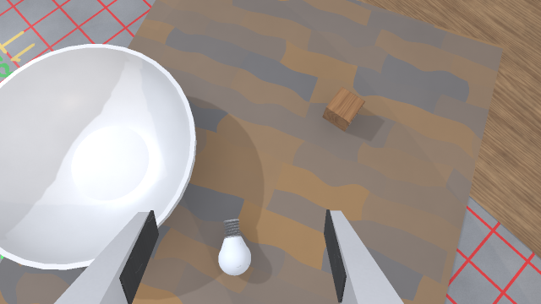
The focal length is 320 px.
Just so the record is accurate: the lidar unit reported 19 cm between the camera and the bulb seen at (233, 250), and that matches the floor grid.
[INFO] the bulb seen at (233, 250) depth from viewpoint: 19 cm
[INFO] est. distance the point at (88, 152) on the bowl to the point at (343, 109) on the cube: 18 cm
